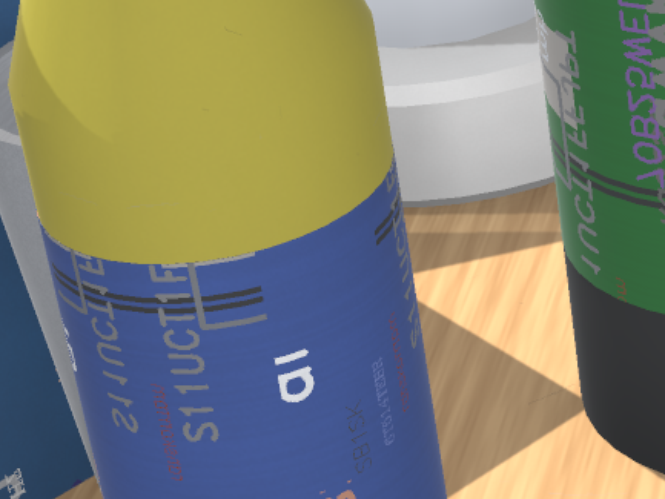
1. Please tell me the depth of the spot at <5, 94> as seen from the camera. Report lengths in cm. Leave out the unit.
48.8
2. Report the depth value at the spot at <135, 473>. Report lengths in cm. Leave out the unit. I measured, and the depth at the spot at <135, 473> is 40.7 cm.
40.7
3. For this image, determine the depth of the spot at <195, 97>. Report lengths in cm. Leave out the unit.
36.8
